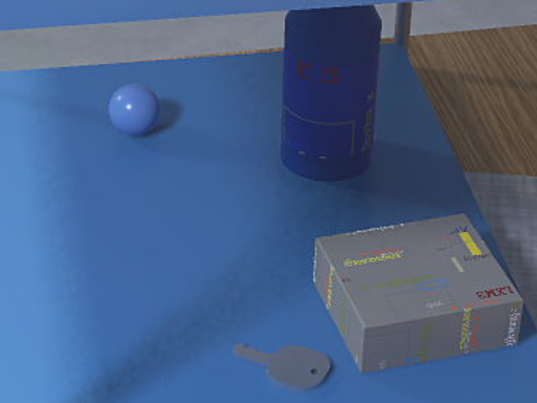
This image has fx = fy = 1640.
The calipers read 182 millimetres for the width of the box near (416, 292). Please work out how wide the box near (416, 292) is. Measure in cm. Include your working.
Actual size ≈ 18.2 cm, as given
There's nothing to calculate: the width is 18.2 cm.
